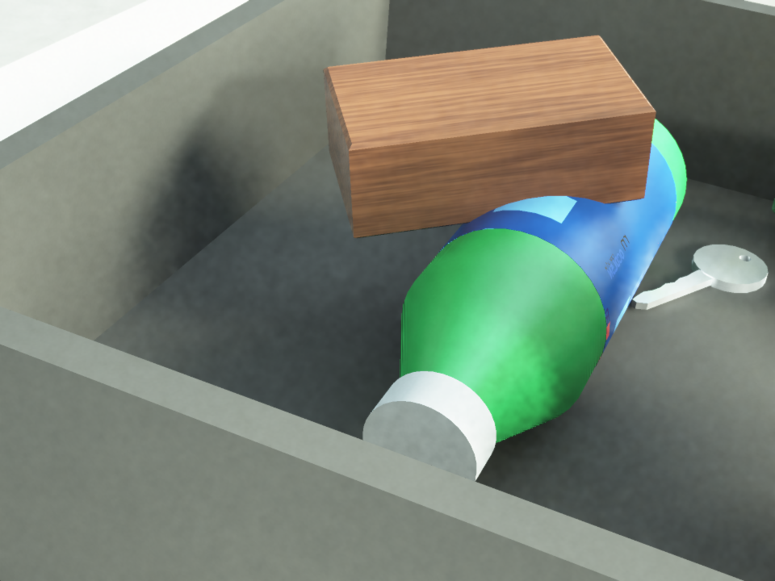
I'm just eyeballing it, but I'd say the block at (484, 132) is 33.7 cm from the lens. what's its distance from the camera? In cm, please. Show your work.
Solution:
Physical size ≈ 9.5 cm
Edges: (330, 154), (655, 115)
Apparent size = √((655 − 330)² + (154 − 115)²) = 327 px
Focal length ≈ 1150 px
Depth = focal length × physical size / apparent size = 1150 × 9.5 / 327 = 33.4 cm
